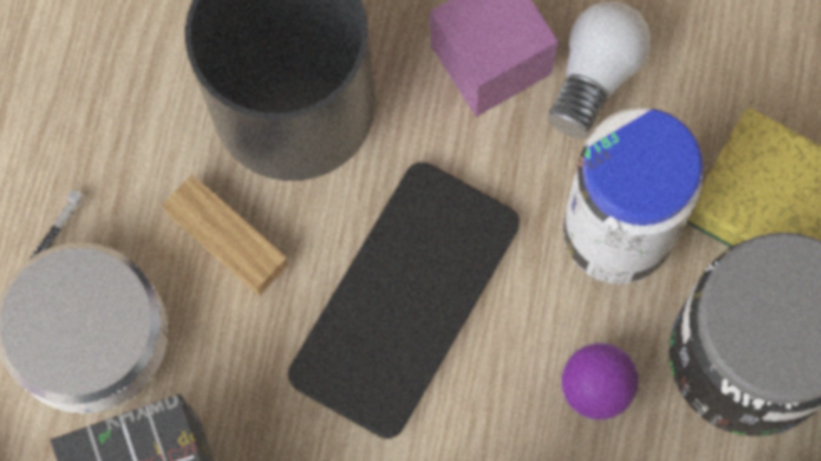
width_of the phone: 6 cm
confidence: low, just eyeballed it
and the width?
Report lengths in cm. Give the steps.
Depth ≈ 91.5 cm
Edge pixels: (348, 267), (460, 331)
Size in the image = √((460 - 348)² + (331 - 267)²) = 129 px
Focal length ≈ 1730 px
Actual size = depth × size in the image / focal length = 91.5 × 129 / 1730 = 6.8 cm
